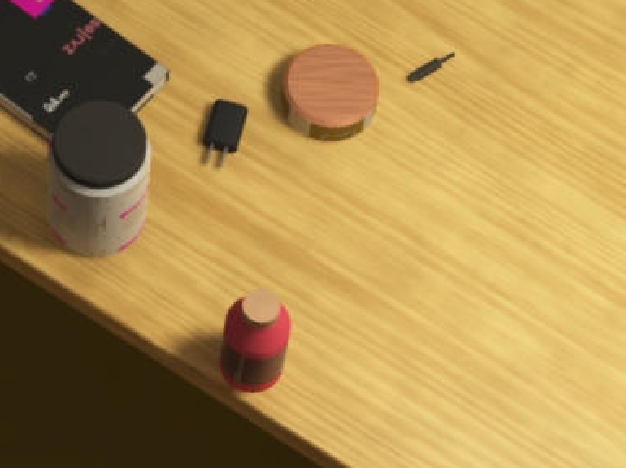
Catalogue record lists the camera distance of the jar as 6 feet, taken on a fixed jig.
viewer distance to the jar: 6 feet
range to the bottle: 6 feet
